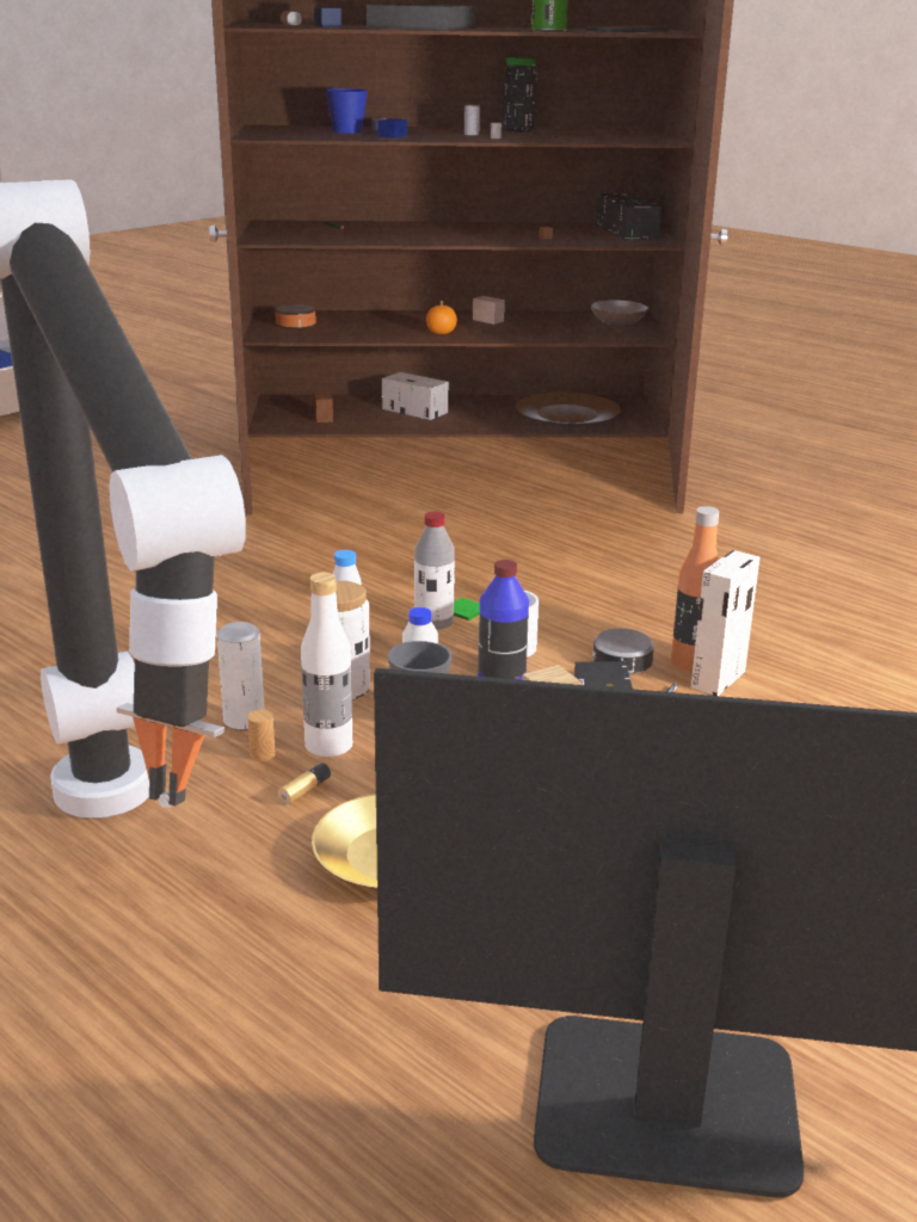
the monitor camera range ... 101.7 cm
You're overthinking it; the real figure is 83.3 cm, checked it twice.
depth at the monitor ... 83.3 cm
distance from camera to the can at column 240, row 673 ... 132 cm
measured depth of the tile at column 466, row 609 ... 161.2 cm
